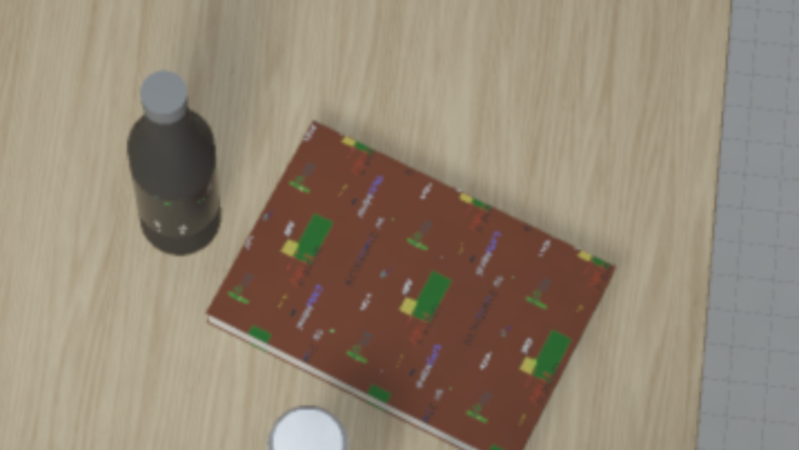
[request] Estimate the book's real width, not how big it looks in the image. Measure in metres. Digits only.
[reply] 0.17
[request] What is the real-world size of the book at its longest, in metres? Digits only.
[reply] 0.24
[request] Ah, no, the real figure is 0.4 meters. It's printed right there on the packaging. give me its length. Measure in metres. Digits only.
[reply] 0.4
